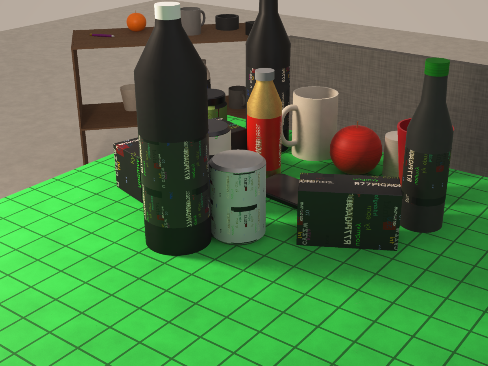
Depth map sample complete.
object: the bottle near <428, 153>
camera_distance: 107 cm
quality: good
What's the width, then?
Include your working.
Depth ≈ 107.0 cm, as given
Edge pixels: (406, 142), (451, 147)
Apparent size = √((451 − 406)² + (147 − 142)²) = 45 px
Focal length ≈ 700 px
Real size = depth × apparent size / focal length = 107.0 × 45 / 700 = 6.9 cm
